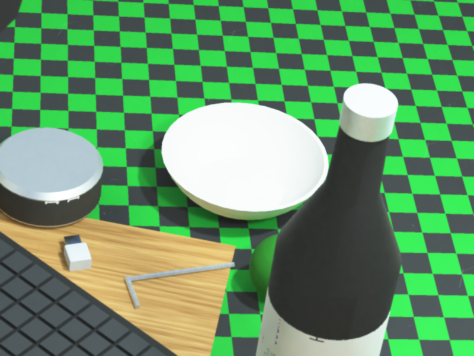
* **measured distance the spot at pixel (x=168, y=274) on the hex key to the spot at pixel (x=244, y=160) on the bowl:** 5.9 in.
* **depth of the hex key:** 46.1 in.
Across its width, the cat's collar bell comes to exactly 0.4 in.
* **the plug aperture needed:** 0.7 in.
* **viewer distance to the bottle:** 35.5 in.
